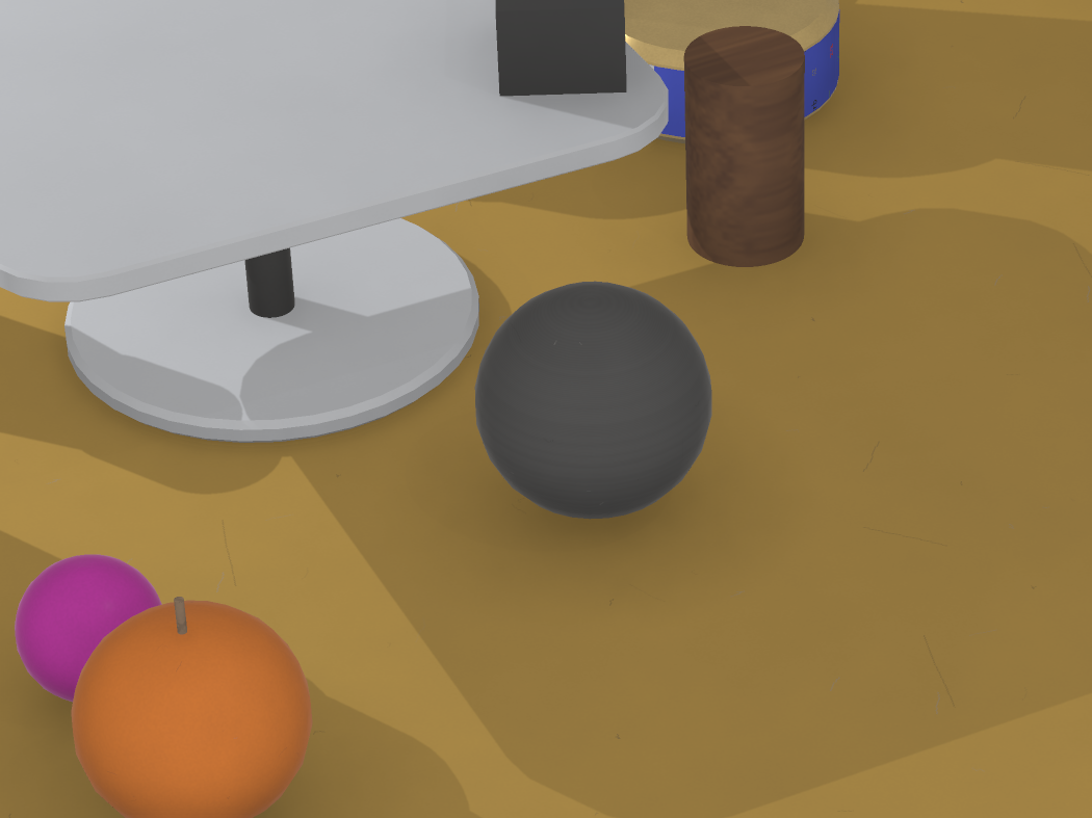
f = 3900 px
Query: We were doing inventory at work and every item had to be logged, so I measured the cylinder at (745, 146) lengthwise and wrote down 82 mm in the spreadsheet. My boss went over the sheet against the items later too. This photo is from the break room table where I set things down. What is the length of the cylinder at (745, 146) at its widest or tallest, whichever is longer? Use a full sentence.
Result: Along its longest axis, the cylinder at (745, 146) measures 82 mm.
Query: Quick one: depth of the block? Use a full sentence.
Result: The z-distance from the camera to the block is 1223 mm.
